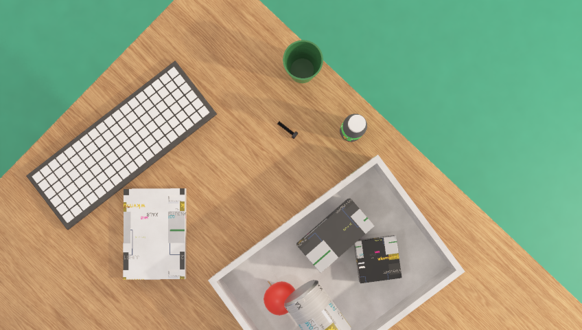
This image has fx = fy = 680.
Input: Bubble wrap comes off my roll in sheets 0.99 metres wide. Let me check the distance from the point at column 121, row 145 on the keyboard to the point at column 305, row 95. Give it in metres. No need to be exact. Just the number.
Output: 0.4
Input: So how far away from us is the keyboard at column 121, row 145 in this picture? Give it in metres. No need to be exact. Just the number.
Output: 1.3
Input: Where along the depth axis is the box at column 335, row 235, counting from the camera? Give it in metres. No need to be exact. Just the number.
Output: 1.2
